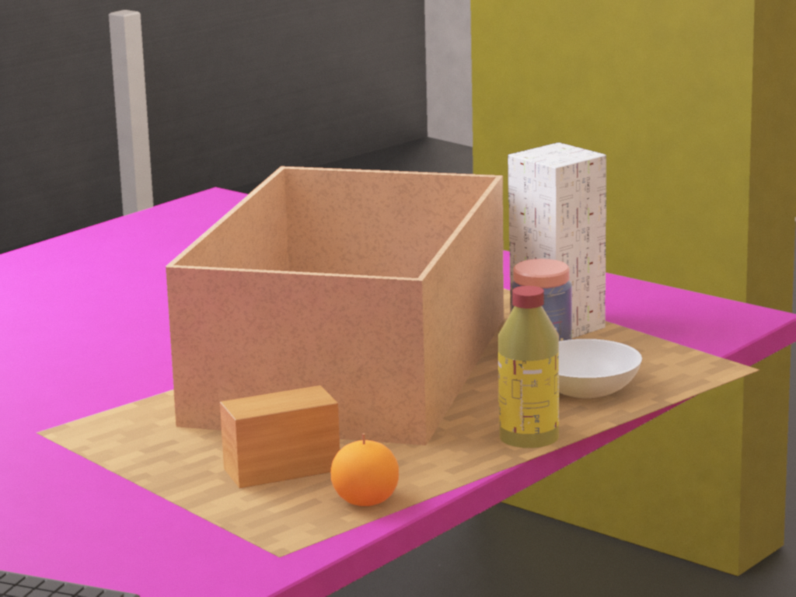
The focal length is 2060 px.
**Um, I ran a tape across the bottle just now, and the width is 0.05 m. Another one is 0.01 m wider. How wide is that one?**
0.06 m

